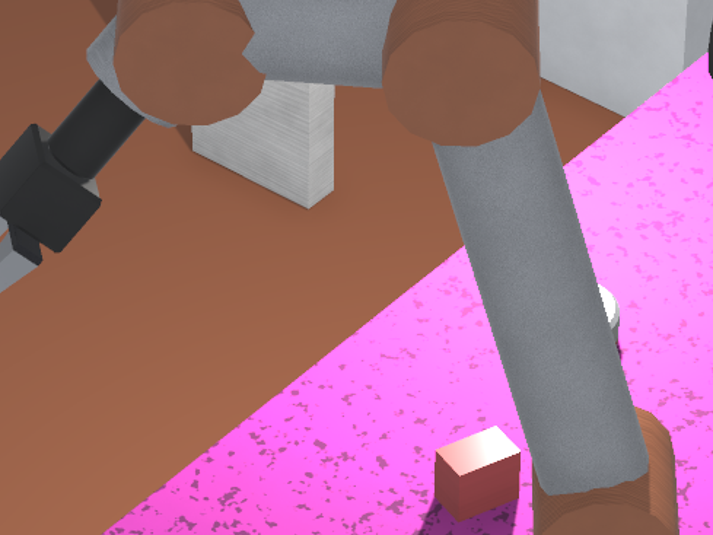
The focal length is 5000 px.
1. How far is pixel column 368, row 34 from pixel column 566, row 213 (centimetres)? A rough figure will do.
About 21 centimeters.
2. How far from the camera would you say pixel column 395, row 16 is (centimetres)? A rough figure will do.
About 341 centimeters.
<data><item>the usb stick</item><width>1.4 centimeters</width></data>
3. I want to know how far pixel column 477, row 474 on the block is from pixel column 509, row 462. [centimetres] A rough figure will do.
About 3 centimeters.
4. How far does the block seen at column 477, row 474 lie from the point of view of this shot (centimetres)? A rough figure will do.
About 394 centimeters.
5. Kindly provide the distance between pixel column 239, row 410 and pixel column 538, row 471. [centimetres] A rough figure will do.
About 140 centimeters.
